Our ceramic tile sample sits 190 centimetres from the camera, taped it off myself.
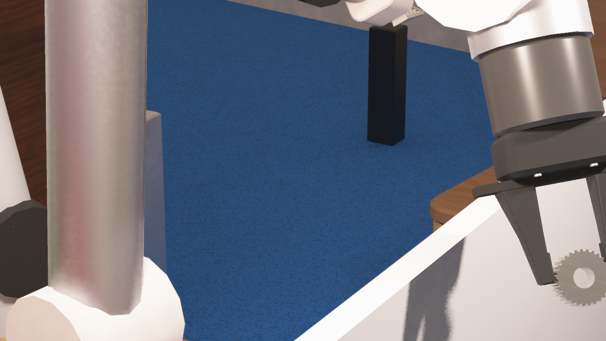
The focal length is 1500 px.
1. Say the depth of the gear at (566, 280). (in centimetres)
87.6 centimetres
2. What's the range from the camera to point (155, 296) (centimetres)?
118.7 centimetres
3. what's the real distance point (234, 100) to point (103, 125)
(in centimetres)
316.5 centimetres
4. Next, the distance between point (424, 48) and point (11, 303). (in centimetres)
345.1 centimetres
